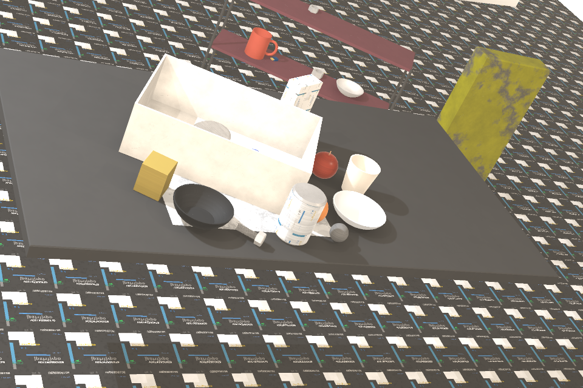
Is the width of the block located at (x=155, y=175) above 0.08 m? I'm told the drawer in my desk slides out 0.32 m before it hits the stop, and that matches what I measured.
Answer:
No
